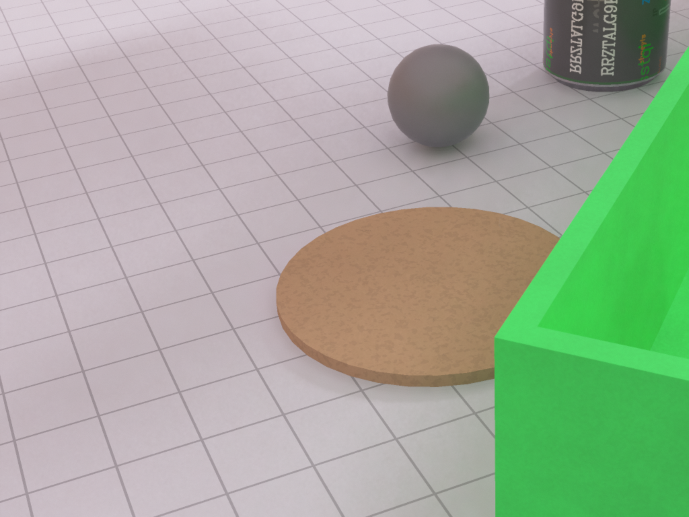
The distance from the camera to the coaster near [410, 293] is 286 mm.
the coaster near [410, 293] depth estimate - 286 mm
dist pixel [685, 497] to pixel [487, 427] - 81 mm
